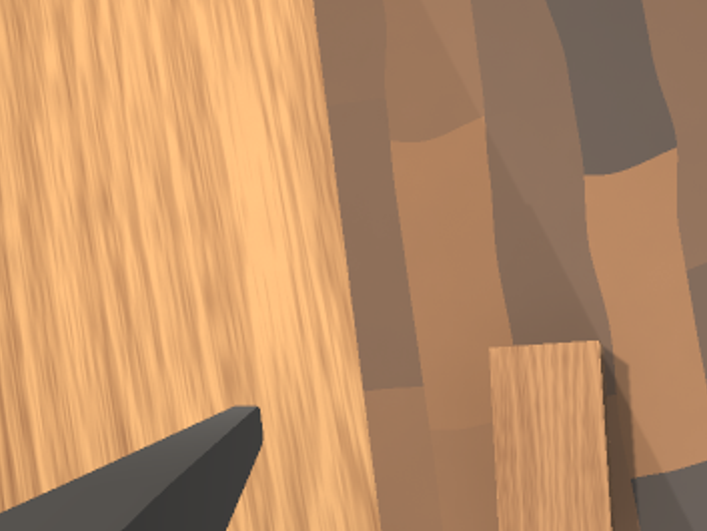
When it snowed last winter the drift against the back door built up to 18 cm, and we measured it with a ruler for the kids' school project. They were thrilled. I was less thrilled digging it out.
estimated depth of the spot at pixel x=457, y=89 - 52 cm
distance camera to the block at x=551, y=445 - 44 cm
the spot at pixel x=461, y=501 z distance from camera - 48 cm
